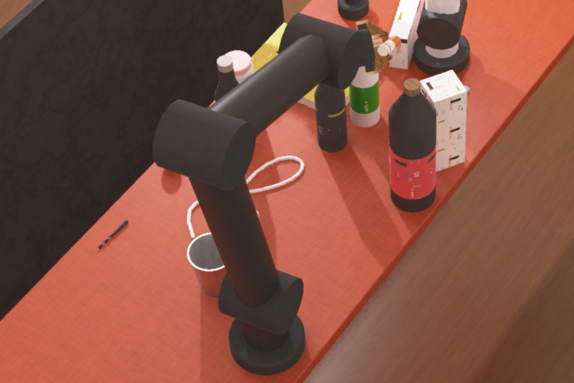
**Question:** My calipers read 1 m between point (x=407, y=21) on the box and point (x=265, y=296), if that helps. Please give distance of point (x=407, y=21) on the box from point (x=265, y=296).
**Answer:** I get 1 m.

